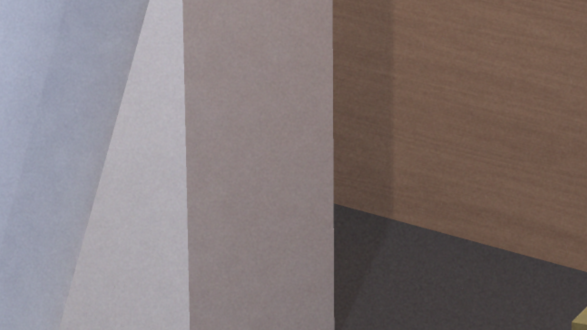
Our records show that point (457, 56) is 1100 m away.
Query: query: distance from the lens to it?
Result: 1100 m can't be right. It looks like about 3.815 m.
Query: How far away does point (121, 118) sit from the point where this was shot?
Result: About 3.224 m.
